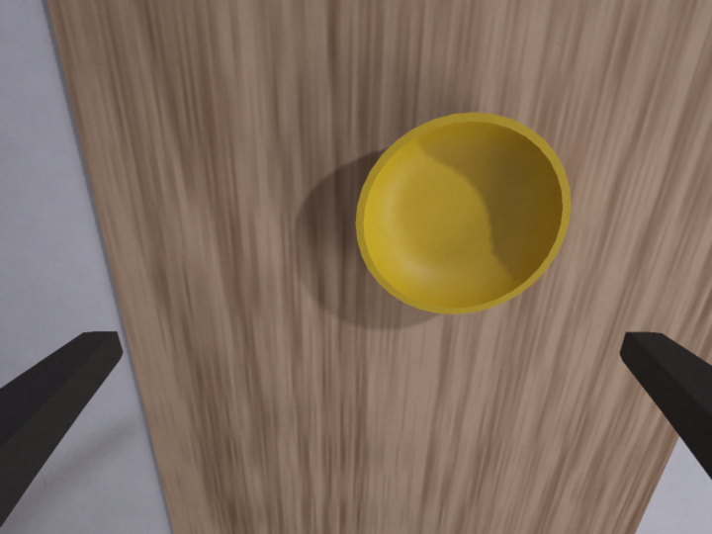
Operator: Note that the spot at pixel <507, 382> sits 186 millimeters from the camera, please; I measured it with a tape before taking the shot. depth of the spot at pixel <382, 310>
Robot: 172 millimeters
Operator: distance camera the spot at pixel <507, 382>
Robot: 186 millimeters
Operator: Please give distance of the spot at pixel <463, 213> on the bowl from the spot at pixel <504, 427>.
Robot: 103 millimeters
